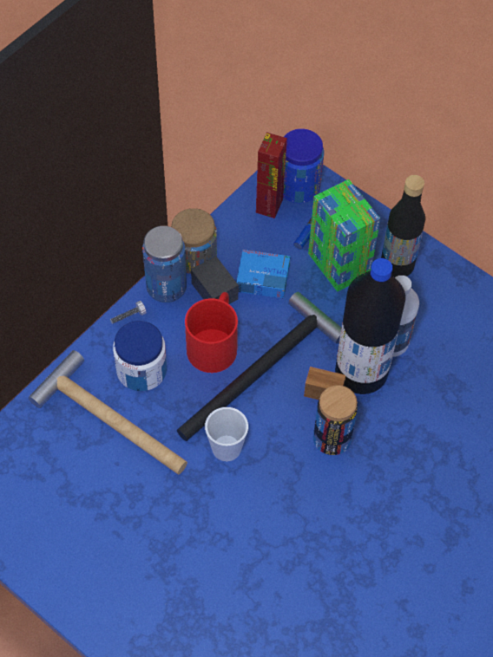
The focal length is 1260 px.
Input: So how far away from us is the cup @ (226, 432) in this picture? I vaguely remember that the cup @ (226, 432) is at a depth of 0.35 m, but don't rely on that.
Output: ~2.02 m.
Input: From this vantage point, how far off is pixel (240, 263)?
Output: ~2.17 m.
